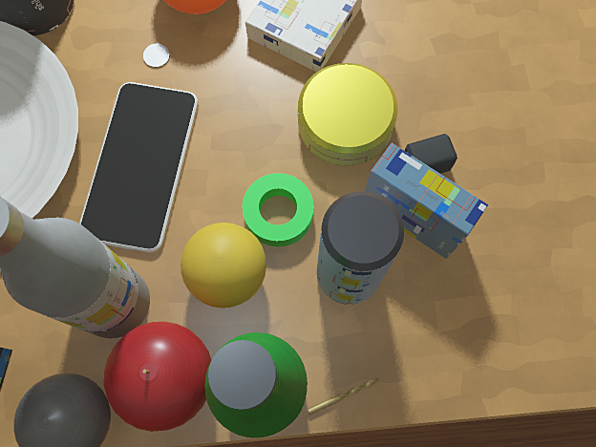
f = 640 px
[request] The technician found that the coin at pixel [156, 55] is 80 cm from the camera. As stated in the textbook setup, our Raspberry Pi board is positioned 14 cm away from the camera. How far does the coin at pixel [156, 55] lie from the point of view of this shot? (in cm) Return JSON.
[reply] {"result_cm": 80}
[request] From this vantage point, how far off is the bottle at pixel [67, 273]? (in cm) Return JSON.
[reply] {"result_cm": 50.1}
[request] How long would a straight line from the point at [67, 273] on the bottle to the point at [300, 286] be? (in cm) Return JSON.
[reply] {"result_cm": 28.5}
